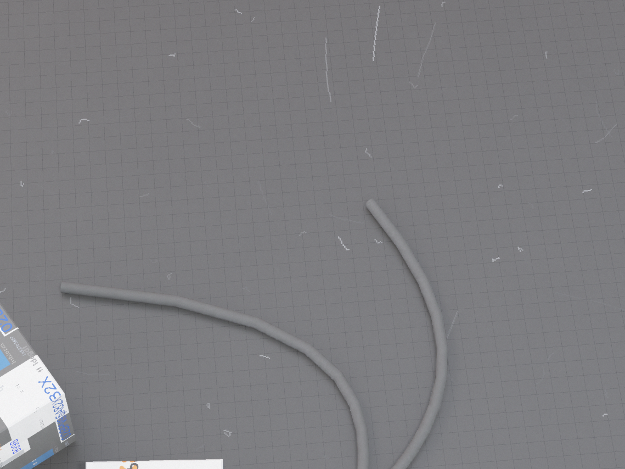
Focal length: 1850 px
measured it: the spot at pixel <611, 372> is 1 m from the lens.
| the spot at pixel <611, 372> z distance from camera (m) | 1 |
